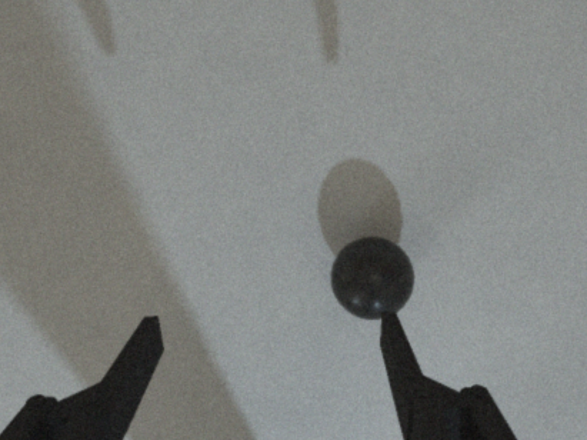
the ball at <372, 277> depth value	0.21 meters
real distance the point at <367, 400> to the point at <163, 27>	0.246 meters
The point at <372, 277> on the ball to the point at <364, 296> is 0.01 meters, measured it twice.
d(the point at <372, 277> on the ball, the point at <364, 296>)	0.01 meters
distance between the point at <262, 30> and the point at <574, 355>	0.27 meters
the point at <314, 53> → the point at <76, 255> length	0.178 meters
